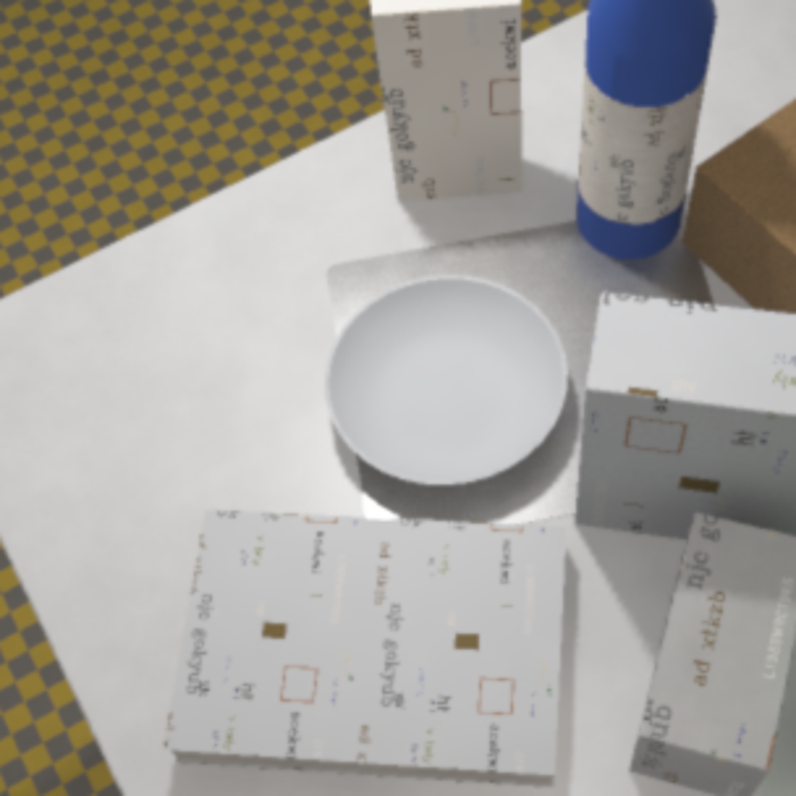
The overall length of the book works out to 22.7 cm.
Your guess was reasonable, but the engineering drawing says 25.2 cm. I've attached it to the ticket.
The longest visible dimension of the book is 25.2 cm.
